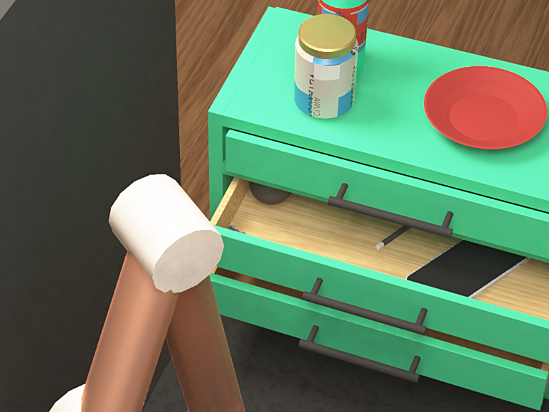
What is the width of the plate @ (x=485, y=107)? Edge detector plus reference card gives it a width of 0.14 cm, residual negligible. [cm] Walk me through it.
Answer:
0.14 cm can't be right, so I'll go by the picture.
Depth ~ 197.0 cm
Opposite edges: (424, 107), (546, 107)
Span in pixels = 546 - 424 = 122 px
Focal length ~ 1680 px
Real span = depth * span in pixels / focal length = 197.0 * 122 / 1680 = 14.3 cm
